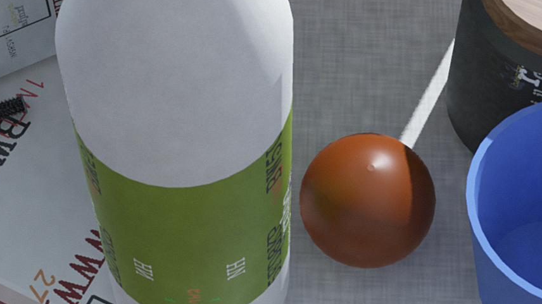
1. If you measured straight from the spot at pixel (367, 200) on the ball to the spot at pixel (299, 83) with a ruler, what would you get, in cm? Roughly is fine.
Measured in 3D, the distance from the spot at pixel (367, 200) on the ball to the spot at pixel (299, 83) is 11 cm.
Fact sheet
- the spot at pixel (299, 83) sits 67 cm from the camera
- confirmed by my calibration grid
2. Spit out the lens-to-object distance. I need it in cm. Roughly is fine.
The distance between the lens and the spot at pixel (299, 83) is 67 cm.
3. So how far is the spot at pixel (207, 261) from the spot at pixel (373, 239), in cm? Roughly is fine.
The distance from the spot at pixel (207, 261) to the spot at pixel (373, 239) is 9 cm.
